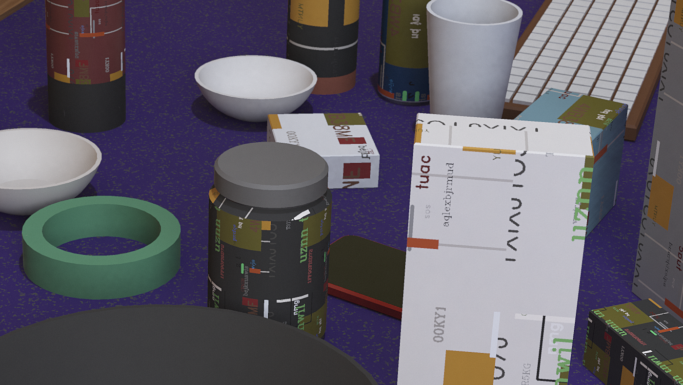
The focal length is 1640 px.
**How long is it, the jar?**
The longest visible dimension of the jar is 103 mm.

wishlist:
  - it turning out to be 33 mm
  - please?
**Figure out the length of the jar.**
The true length of the jar, not its pixel size, is 103 mm.

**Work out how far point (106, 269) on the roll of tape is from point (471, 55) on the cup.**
The vector from point (106, 269) on the roll of tape to point (471, 55) on the cup has a length of 348 mm.

